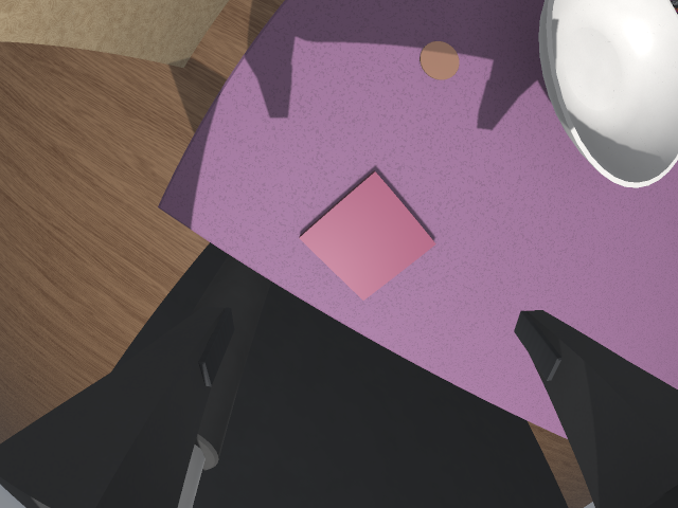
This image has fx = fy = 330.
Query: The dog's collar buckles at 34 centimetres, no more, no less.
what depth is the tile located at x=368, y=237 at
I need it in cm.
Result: approximately 17.9 centimetres
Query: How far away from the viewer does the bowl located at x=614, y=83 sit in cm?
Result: approximately 13.8 centimetres
